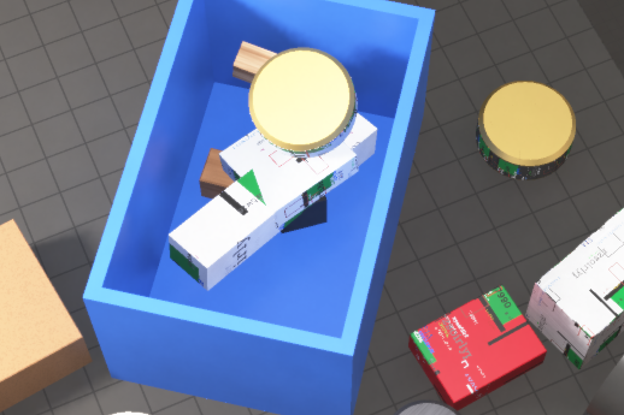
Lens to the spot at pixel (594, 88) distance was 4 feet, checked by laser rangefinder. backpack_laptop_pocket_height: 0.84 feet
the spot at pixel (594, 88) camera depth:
4 feet
